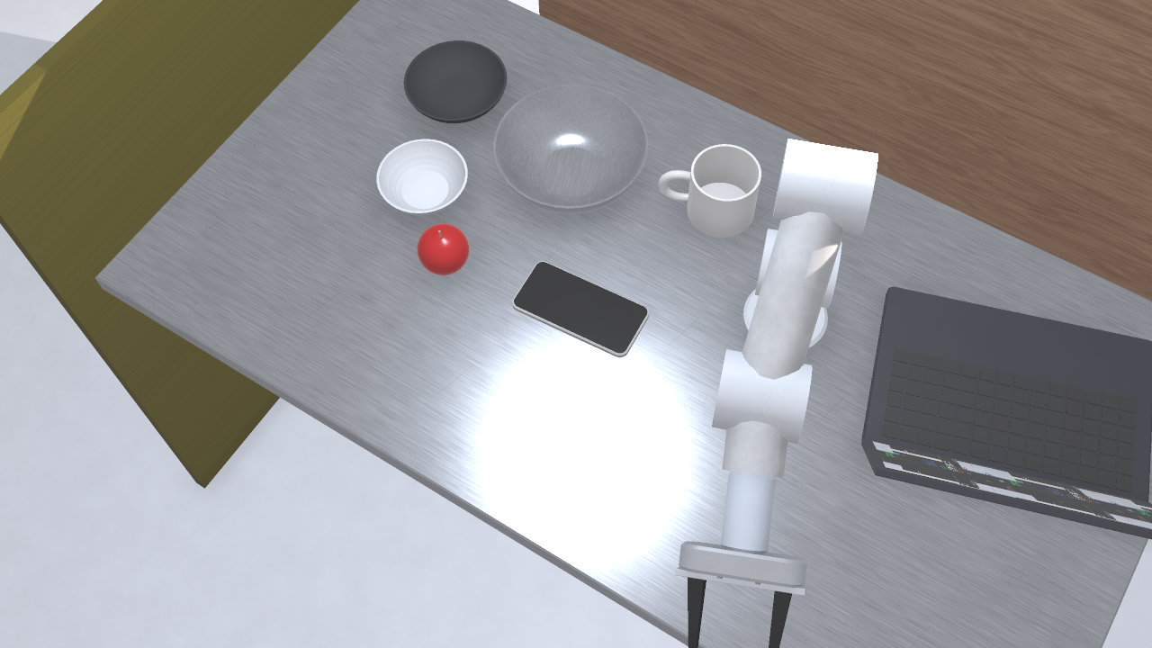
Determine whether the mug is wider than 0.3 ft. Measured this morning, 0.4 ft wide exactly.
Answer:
yes
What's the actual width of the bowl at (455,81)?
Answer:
roughly 0.5 ft
